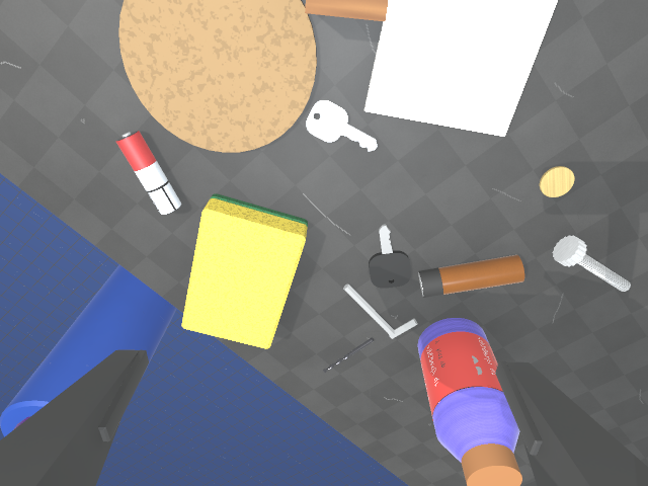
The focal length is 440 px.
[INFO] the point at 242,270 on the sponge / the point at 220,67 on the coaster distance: 12 cm
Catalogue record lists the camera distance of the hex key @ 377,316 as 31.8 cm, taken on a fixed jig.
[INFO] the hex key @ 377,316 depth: 31.8 cm
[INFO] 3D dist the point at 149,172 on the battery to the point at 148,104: 3.8 cm
